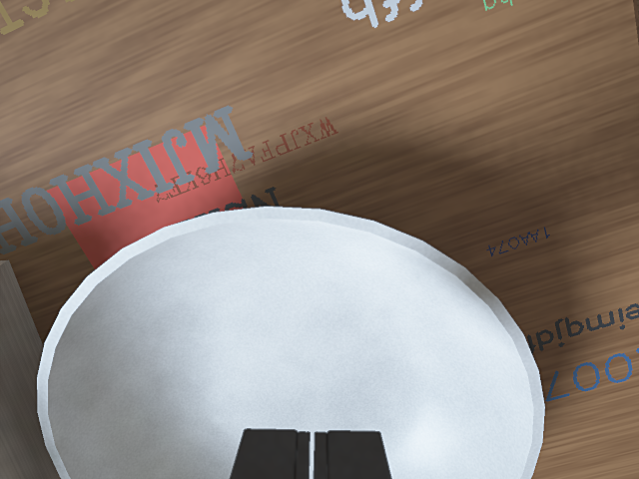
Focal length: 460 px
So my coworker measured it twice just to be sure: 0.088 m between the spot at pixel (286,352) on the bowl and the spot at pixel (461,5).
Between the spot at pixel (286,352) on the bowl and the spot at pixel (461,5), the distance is 0.088 m.
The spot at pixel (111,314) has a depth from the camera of 0.101 m.
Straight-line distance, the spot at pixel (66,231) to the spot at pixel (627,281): 0.136 m.
